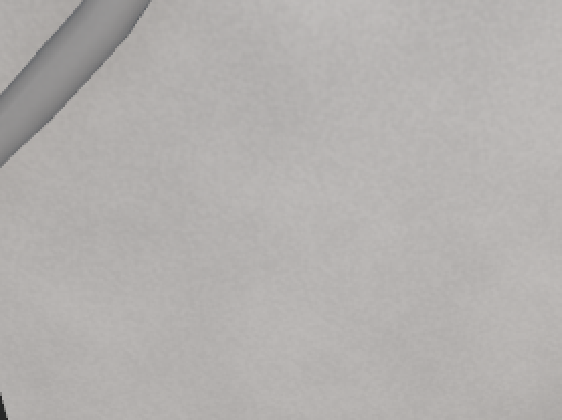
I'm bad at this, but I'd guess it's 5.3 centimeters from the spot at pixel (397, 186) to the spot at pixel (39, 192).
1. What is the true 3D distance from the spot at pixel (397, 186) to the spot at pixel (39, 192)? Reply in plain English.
A string stretched from the spot at pixel (397, 186) to the spot at pixel (39, 192) would measure 4.7 centimeters.
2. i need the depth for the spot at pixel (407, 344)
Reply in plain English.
The distance from the camera to the spot at pixel (407, 344) is 11.5 centimeters.
